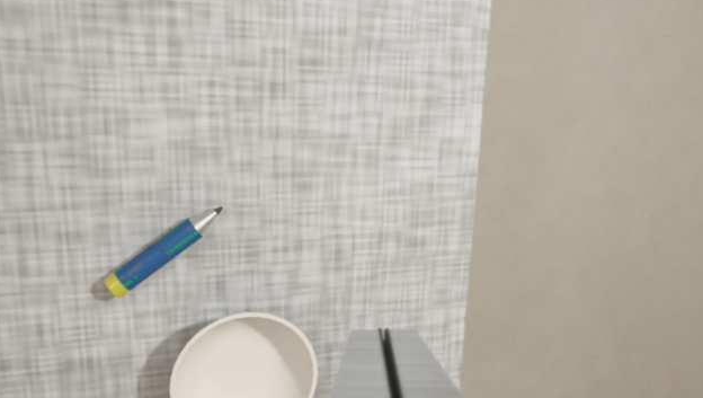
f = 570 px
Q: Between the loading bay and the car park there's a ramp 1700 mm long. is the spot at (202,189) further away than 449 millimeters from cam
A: No
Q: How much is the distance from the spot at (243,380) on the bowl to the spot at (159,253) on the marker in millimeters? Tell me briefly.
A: About 119 millimeters apart.
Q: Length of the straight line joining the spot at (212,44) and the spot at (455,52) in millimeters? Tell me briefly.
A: Somewhere around 176 millimeters.
